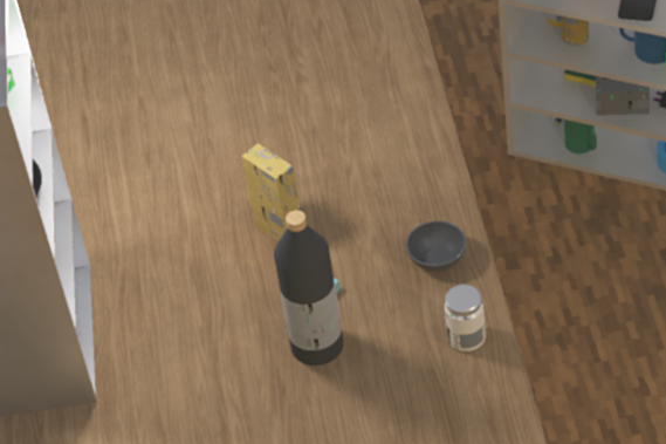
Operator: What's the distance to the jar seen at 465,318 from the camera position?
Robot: 3.32 metres
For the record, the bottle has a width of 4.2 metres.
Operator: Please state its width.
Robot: It looks closer to 0.09 metres, so I'd double-check that 4.2 metres.
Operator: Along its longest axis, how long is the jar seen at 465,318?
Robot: 0.11 metres
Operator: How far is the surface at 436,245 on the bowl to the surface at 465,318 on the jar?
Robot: 0.25 metres
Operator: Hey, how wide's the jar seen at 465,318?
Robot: 0.06 metres
